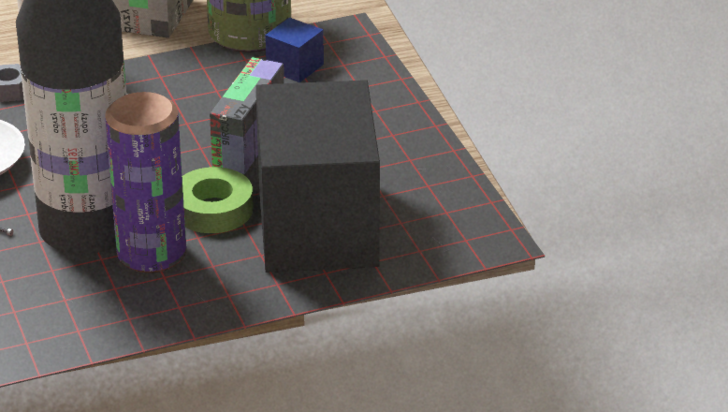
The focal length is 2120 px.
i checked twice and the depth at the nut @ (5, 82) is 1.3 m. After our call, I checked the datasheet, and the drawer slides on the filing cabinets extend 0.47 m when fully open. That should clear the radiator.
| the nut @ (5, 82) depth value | 1.3 m |
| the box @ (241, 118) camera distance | 1.2 m |
